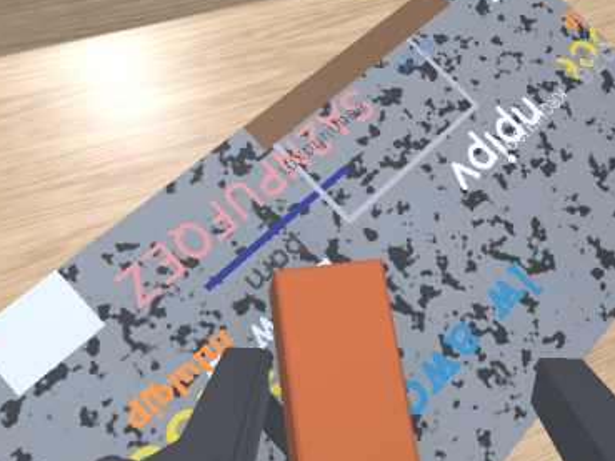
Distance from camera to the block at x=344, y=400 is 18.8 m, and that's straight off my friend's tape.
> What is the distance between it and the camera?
Roughly 18.8 centimetres. The 18.8 m figure must have the wrong number or unit.
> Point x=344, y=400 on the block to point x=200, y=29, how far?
about 21 centimetres
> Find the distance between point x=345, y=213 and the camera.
about 26.2 centimetres
